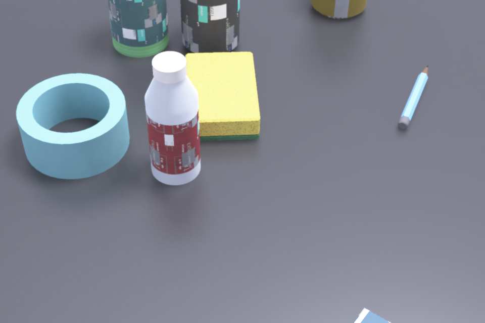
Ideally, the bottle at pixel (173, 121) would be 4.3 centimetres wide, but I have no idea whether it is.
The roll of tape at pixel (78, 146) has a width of 10.3 centimetres.
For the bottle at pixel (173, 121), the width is 4.8 centimetres.
